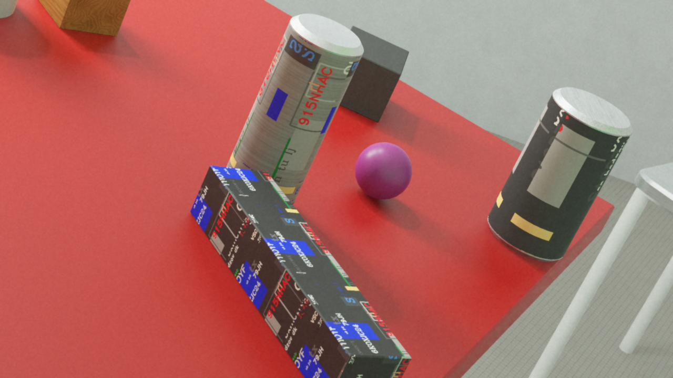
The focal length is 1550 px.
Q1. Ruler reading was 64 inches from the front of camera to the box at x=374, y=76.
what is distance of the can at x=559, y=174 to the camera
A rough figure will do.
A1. About 57 inches.

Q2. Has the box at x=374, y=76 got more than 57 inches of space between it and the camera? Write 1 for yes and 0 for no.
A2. 1

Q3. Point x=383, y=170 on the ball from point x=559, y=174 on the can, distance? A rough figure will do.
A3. About 7 inches.

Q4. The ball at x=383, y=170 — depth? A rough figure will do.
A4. About 57 inches.

